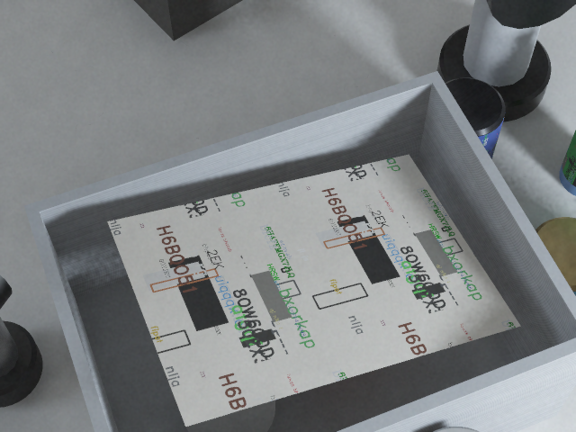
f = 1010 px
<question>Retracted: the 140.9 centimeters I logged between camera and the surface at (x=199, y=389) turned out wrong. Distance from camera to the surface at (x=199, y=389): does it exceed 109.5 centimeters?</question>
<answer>nope</answer>
